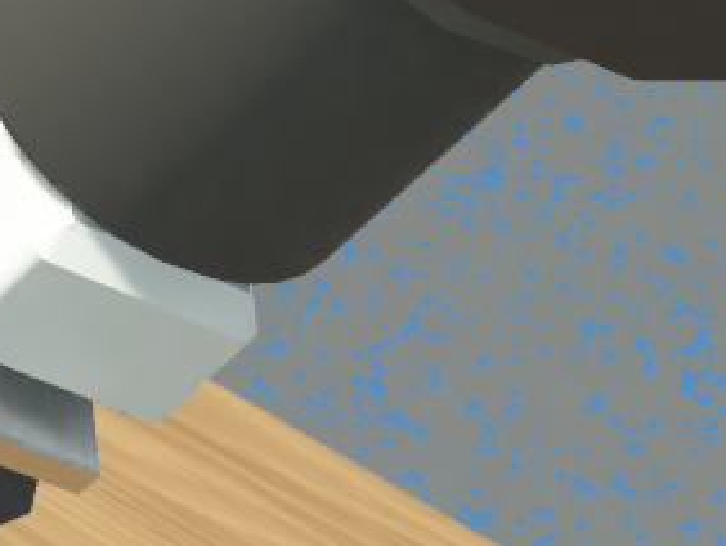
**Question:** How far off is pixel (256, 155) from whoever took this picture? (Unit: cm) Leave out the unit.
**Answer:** 66.9

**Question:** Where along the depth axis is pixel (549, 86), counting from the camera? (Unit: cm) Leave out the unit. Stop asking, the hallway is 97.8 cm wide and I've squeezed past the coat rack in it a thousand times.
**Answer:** 240.8

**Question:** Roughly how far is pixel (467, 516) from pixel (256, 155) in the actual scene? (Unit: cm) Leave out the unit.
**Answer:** 155.8

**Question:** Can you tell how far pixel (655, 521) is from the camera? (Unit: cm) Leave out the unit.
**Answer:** 222

